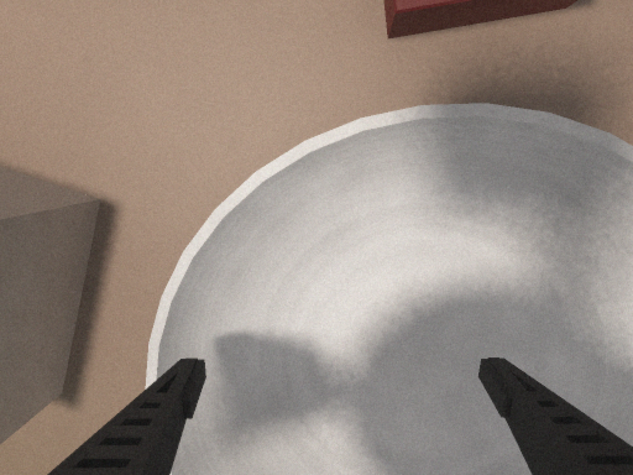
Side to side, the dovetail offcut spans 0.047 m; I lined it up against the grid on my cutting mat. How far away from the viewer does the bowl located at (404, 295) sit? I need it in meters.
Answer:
0.149
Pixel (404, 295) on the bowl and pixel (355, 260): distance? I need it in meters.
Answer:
0.021
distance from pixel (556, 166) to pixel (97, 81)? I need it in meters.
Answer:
0.145
